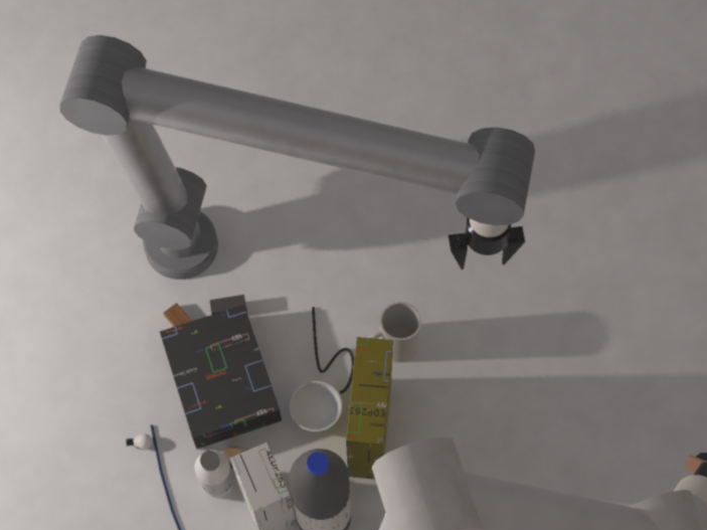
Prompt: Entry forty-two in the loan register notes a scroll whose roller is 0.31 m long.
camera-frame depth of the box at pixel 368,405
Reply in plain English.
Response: The scene depth at the box at pixel 368,405 is 2.13 m.

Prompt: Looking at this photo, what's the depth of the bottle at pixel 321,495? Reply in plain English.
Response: The camera is separated from the bottle at pixel 321,495 by 2.02 m.

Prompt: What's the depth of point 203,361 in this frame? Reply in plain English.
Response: Point 203,361 has a depth from the camera of 2.31 m.

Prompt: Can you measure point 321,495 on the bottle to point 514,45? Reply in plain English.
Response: A string stretched from point 321,495 on the bottle to point 514,45 would measure 1.03 m.

